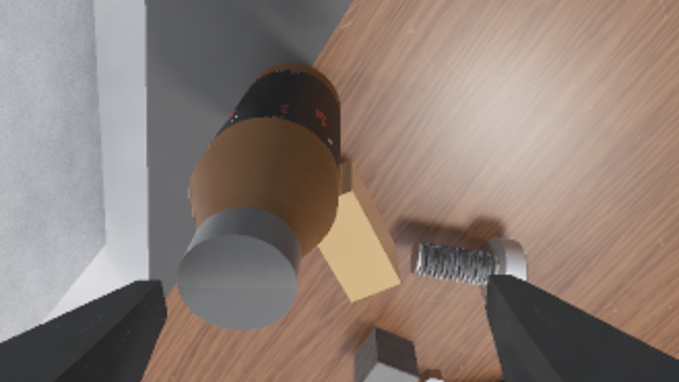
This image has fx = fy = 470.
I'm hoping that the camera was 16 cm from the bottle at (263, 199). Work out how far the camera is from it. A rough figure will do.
13 cm.
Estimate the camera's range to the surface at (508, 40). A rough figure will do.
23 cm.
